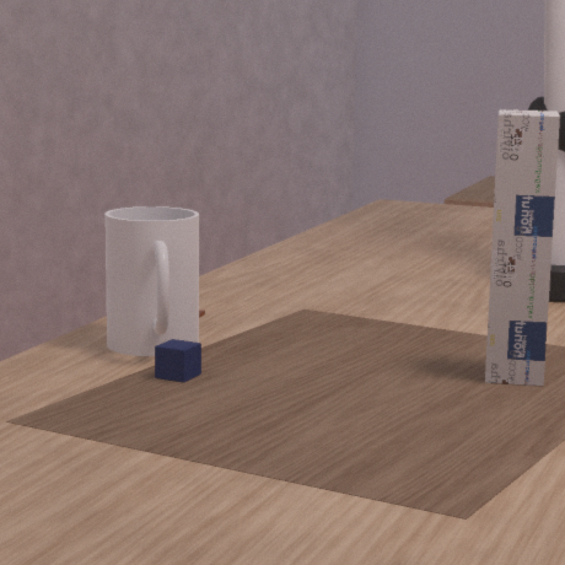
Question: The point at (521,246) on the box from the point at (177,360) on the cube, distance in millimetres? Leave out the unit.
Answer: 271

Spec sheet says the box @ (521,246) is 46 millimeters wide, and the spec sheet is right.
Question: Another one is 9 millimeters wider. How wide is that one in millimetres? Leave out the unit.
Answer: 55

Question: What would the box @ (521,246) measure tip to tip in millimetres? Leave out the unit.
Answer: 217

